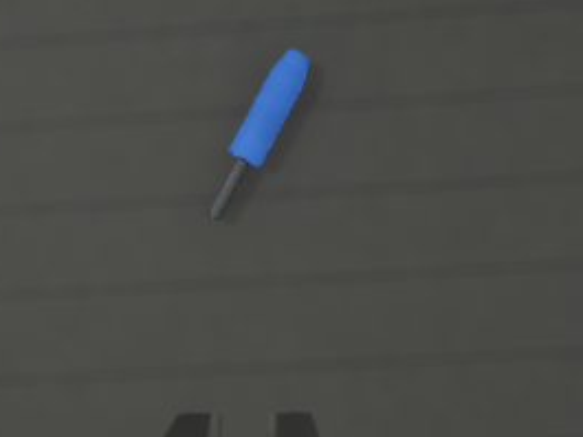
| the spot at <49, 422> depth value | 8.9 inches. |
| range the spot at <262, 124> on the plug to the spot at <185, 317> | 2.3 inches. |
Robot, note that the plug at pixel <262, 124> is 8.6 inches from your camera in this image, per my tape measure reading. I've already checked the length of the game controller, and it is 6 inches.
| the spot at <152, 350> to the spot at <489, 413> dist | 3.7 inches. |
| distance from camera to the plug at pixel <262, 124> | 8.6 inches. |
